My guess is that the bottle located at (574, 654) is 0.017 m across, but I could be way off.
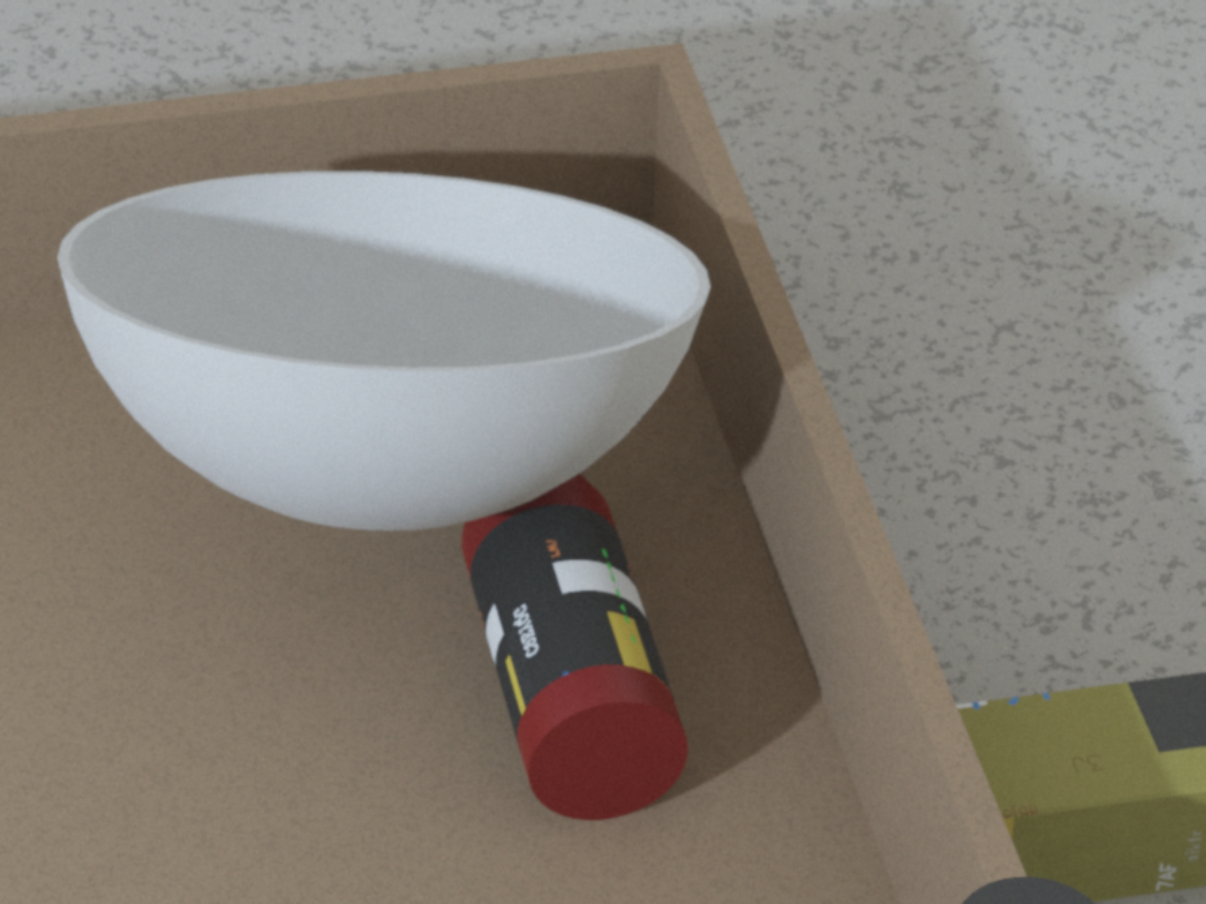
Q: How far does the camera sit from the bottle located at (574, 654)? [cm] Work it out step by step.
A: True span ~ 4.4 cm
Opposite edges: (499, 678), (649, 628)
Apparent span = sqrt((649 - 499)**2 + (678 - 628)**2) = 158 px
Focal length ~ 3960 px
Distance = focal length * true span / apparent span = 3960 * 4.4 / 158 = 110.3 cm
